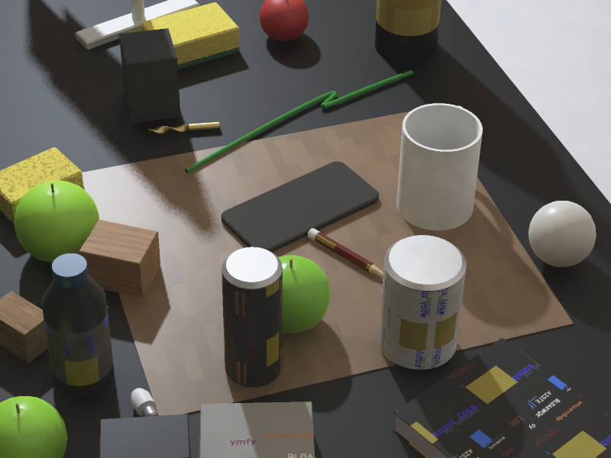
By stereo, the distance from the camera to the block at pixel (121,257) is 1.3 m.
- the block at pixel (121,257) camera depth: 1.3 m
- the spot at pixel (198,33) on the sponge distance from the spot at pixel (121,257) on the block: 0.39 m
